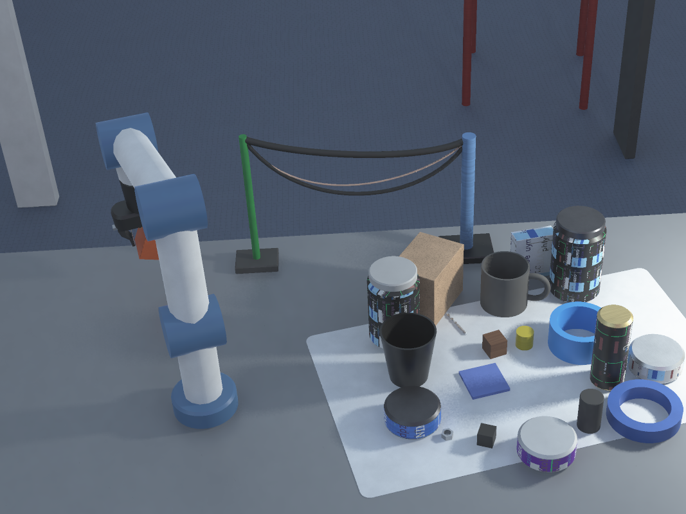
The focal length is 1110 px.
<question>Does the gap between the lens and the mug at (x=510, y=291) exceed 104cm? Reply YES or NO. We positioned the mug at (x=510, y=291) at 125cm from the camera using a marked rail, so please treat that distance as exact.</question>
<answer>YES.</answer>
